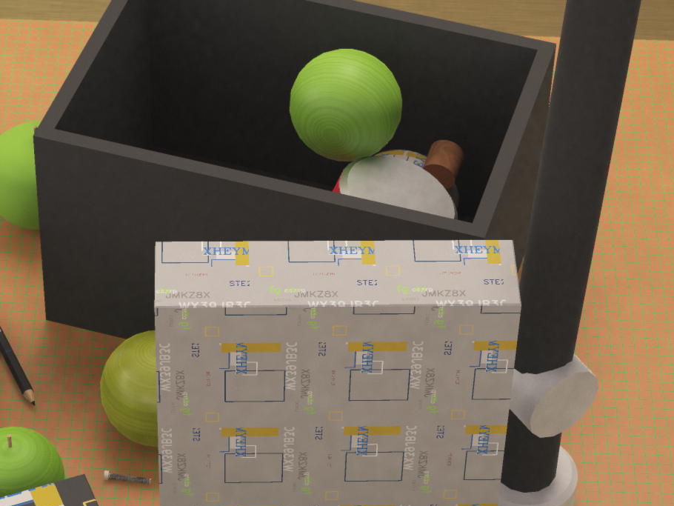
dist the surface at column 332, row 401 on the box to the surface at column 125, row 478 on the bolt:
24 cm
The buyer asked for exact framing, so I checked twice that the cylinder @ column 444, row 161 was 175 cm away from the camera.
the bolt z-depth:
165 cm
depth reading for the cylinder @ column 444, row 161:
175 cm
